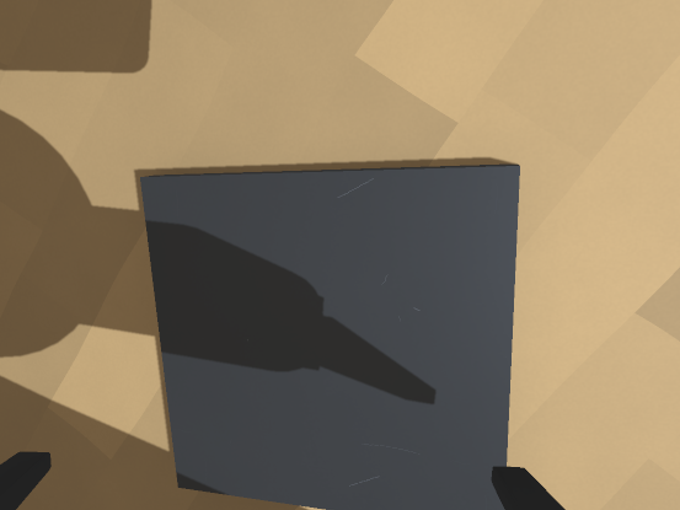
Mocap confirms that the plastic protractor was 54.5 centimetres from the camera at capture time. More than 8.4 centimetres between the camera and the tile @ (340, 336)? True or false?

True.

